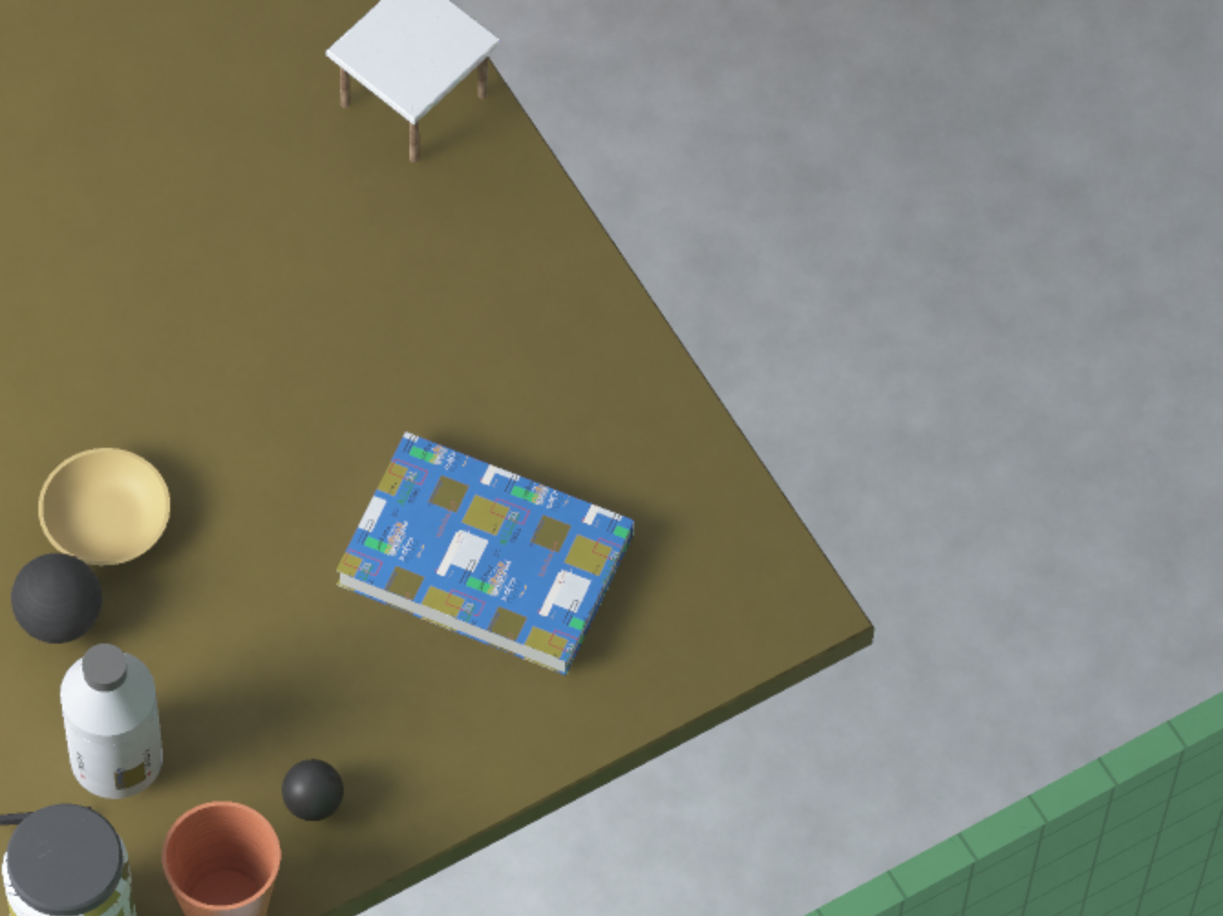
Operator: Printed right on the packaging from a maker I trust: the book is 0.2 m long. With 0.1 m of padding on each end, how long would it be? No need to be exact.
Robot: 0.4 m
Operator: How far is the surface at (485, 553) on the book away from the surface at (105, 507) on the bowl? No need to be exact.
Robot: 0.3 m
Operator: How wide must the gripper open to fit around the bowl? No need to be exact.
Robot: 0.1 m
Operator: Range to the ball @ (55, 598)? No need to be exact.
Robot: 4.3 m
